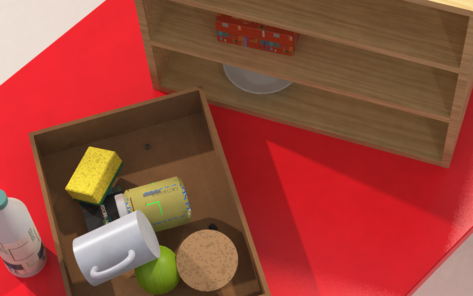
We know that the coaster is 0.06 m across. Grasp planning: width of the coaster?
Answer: 0.06 m
